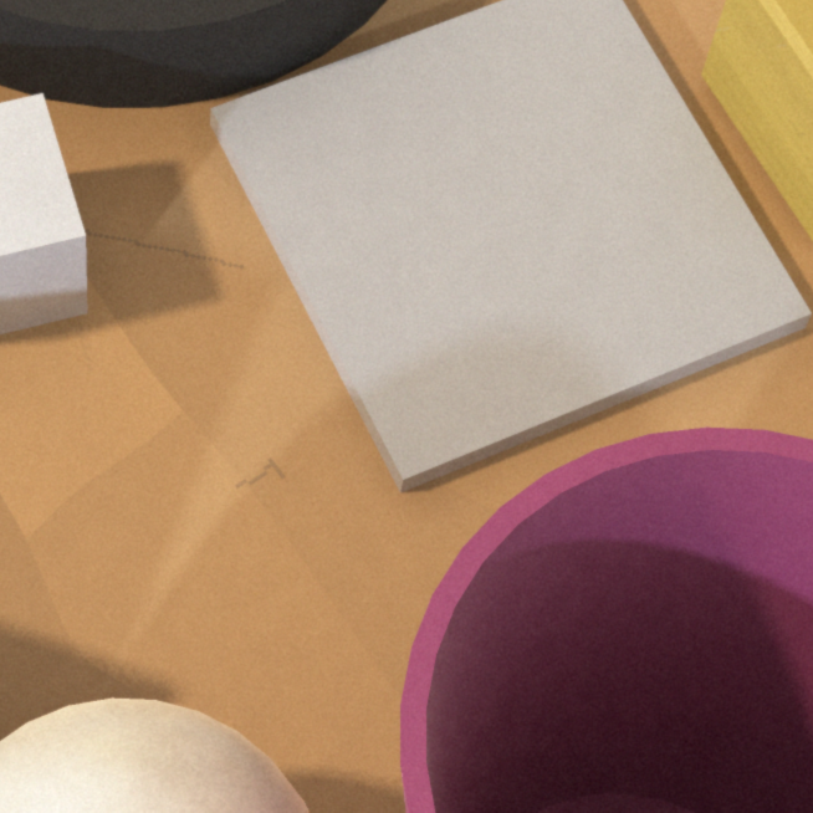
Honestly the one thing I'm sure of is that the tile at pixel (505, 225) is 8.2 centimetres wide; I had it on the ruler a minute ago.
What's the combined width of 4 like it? 32.8 centimetres
